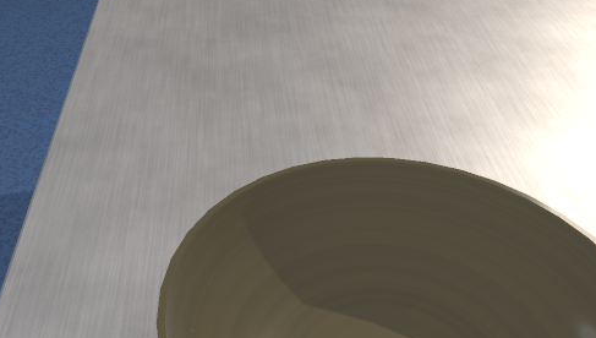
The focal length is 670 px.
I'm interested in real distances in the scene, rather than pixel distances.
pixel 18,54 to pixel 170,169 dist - 155.7 cm
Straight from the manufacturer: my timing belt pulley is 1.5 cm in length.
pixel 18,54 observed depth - 175.9 cm
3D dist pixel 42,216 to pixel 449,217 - 20.6 cm
